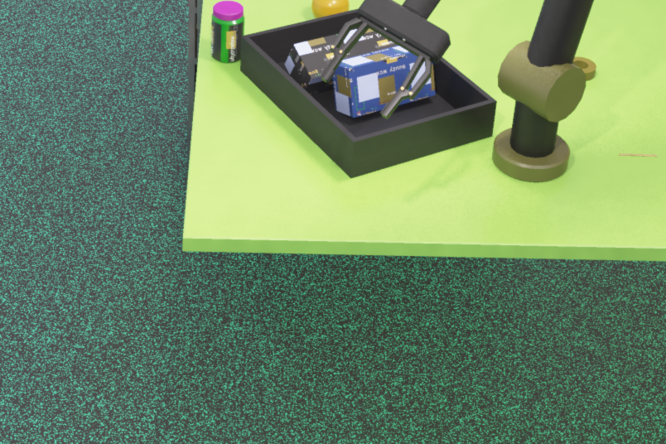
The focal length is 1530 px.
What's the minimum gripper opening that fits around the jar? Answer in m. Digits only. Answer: 0.06
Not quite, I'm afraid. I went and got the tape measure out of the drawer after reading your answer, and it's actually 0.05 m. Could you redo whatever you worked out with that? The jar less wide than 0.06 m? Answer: yes
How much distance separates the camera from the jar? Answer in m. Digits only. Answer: 2.37
